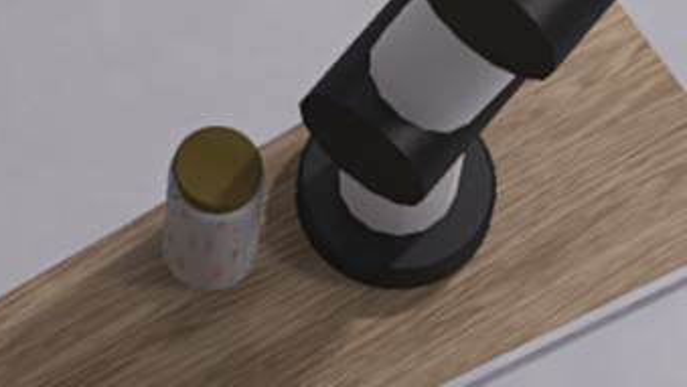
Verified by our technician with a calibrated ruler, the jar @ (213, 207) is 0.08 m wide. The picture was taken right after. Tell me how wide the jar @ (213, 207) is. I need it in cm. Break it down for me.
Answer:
True span: about 8.0 cm (from the question)
So the width is 8.0 cm.
